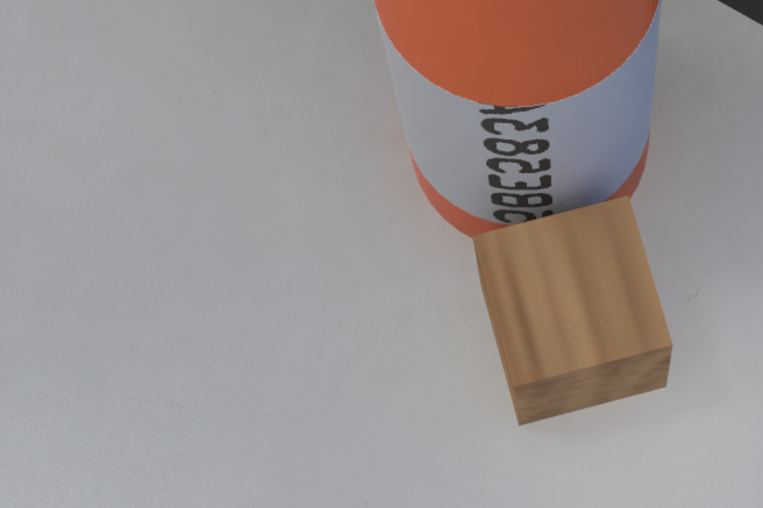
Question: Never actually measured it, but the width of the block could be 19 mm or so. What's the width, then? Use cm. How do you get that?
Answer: Depth ≈ 34.1 cm
Endpoints: (493, 331), (655, 288)
Size in pixels = sqrt((655 - 493)^2 + (331 - 288)^2) = 168 px
Focal length ≈ 1940 px
Actual size = depth * size in pixels / focal length = 34.1 * 168 / 1940 = 3.0 cm
